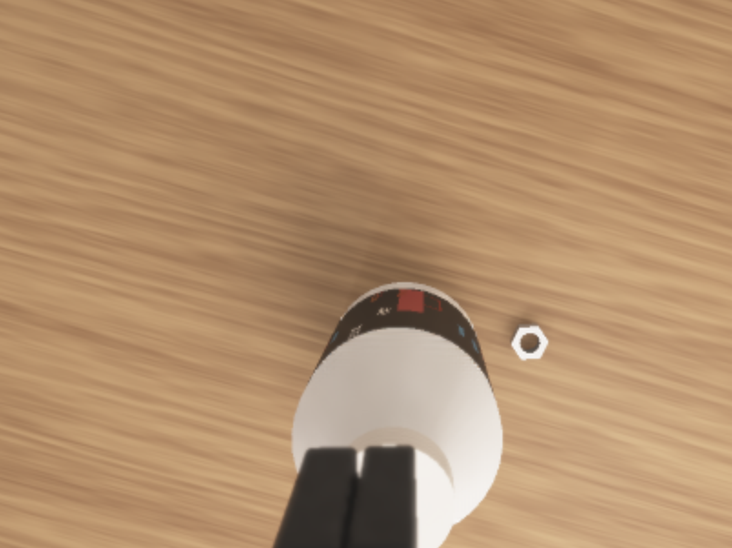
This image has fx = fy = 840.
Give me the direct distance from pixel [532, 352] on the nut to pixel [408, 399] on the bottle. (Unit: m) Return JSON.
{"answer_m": 0.125}

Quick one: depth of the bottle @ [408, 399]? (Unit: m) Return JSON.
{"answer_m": 0.218}

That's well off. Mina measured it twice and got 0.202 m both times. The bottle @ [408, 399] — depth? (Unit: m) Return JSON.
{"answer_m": 0.202}

